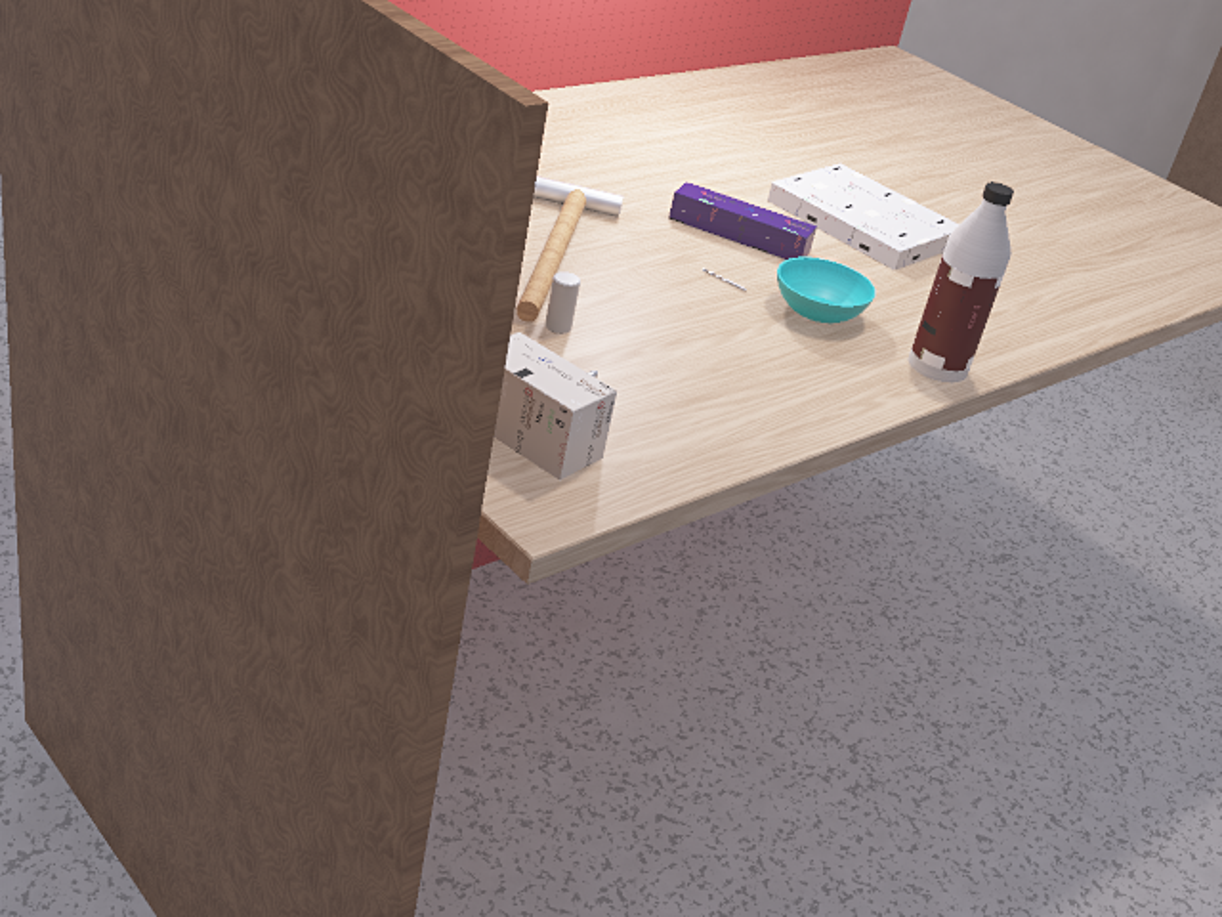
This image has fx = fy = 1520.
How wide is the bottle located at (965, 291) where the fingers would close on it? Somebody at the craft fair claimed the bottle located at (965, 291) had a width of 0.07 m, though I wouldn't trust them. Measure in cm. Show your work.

Depth ≈ 162.8 cm
Opposite edges: (939, 272), (997, 291)
Size in pixels = √((997 − 939)² + (291 − 272)²) = 61 px
Physical size = depth × size in pixels ÷ focal length = 162.8 × 61 ÷ 1520 = 6.5 cm
